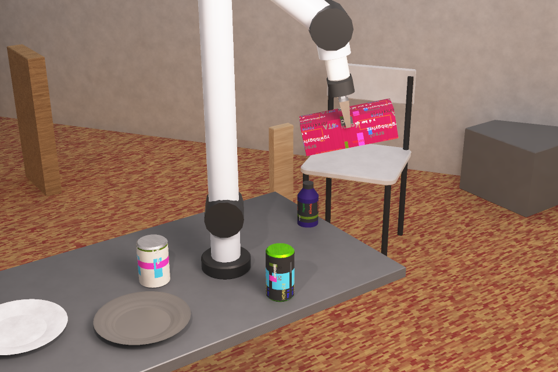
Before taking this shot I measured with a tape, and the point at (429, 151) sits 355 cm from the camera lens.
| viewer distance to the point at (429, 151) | 355 cm |
